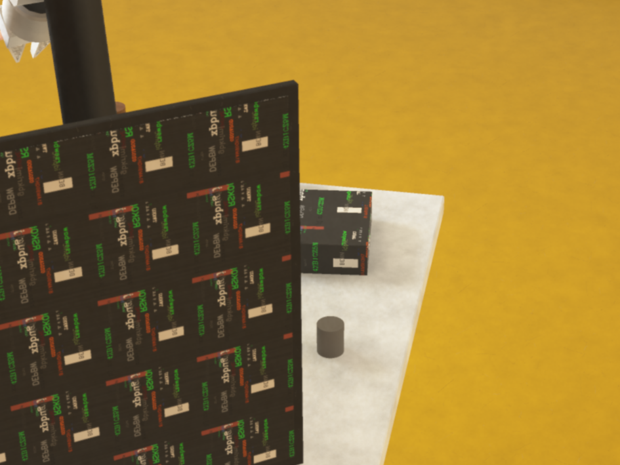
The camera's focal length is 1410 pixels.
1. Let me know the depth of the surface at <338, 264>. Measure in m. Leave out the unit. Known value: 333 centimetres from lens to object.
3.33
